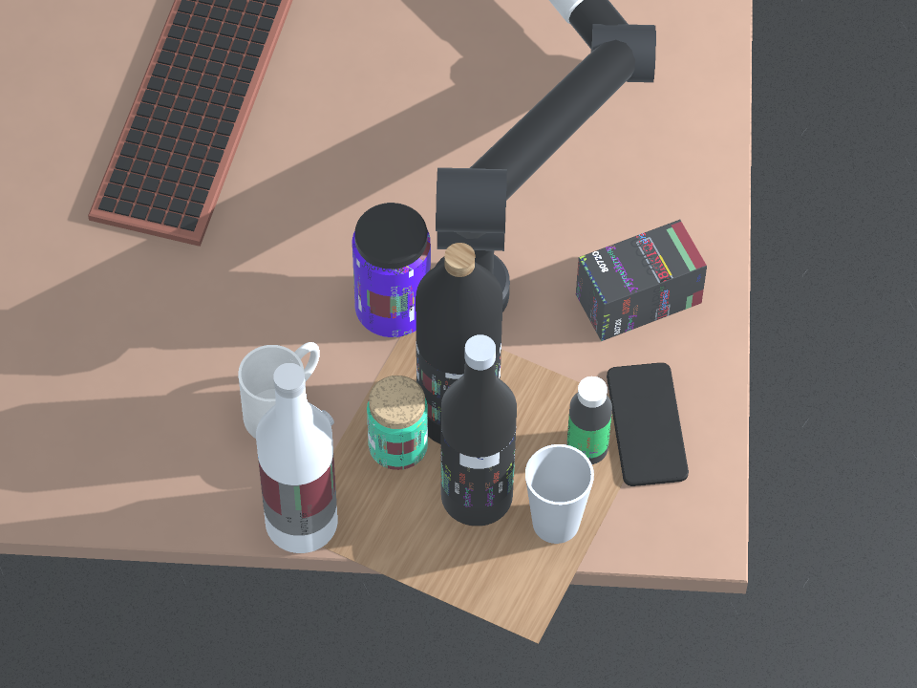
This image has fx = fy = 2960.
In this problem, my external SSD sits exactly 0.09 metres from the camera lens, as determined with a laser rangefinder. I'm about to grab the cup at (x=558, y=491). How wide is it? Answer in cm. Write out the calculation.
Depth ≈ 300.4 cm
Edges: (528, 494), (588, 494)
Apparent size = 588 - 528 = 60 px
Actual size = depth * apparent size / focal length = 300.4 * 60 / 2960 = 6.1 cm
